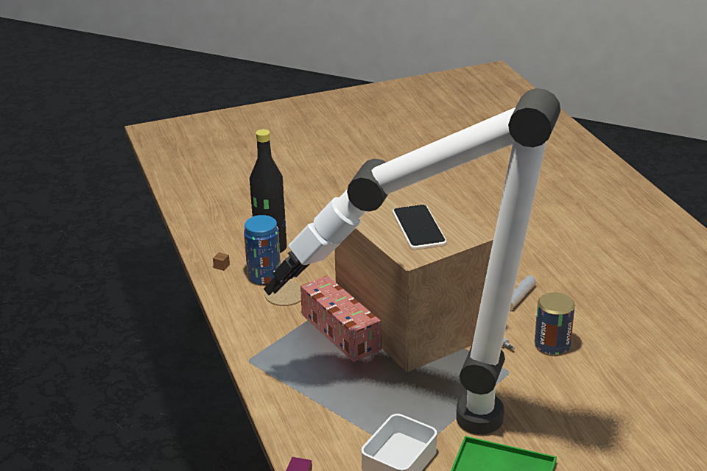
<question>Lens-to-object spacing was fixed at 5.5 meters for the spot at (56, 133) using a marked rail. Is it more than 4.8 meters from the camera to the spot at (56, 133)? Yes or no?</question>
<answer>yes</answer>
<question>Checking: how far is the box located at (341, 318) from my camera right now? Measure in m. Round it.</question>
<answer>2.6 meters</answer>
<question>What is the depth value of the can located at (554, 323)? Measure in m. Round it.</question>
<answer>2.6 meters</answer>
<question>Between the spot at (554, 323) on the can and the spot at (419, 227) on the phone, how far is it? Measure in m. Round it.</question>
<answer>0.4 meters</answer>
